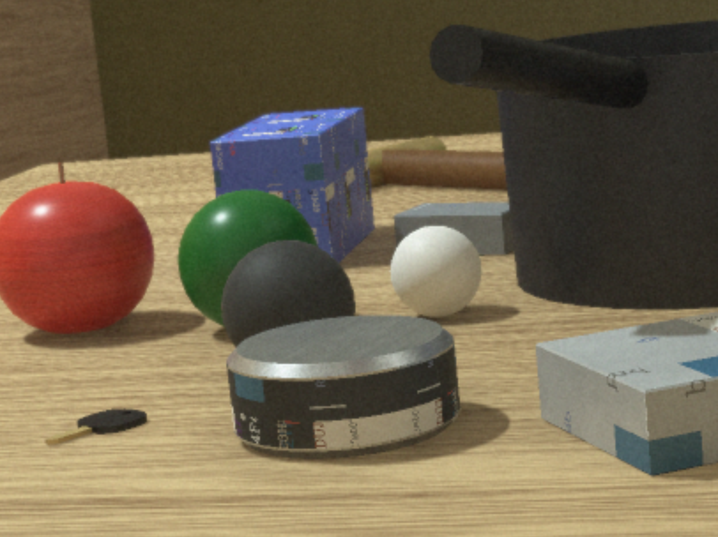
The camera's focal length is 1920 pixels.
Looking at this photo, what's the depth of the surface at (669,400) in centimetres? 62.2
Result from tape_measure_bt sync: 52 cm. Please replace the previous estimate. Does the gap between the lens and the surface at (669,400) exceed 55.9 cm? Nope.
